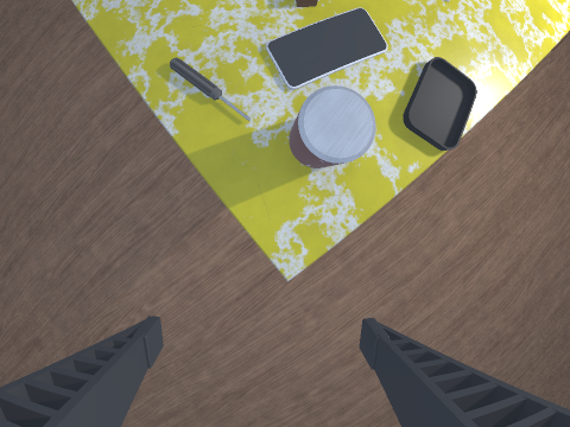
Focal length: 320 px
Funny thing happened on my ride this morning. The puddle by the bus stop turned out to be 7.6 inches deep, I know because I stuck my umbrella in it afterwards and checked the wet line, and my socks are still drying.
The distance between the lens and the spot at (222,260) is 42.9 inches.
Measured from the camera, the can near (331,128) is 9.7 inches away.
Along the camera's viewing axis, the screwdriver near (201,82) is 13.3 inches out.
